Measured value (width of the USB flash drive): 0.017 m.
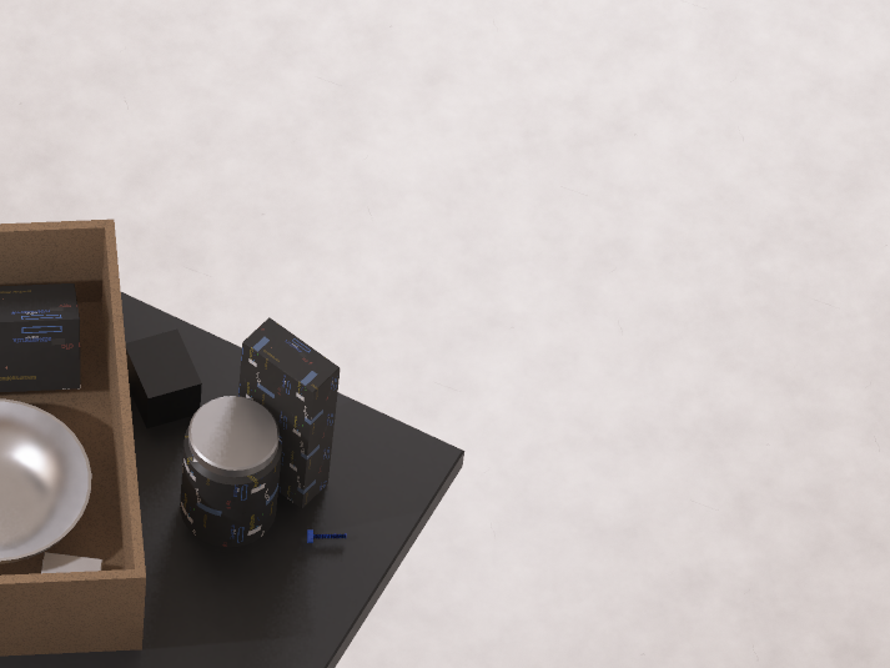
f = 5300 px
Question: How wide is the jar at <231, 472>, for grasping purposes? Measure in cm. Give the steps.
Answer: Depth: about 480.9 cm
Opposite edges: (182, 468), (279, 474)
Apparent size = sqrt((279 - 182)^2 + (474 - 468)^2) = 97 px
Actual size = depth * apparent size / focal length = 480.9 * 97 / 5300 = 8.8 cm
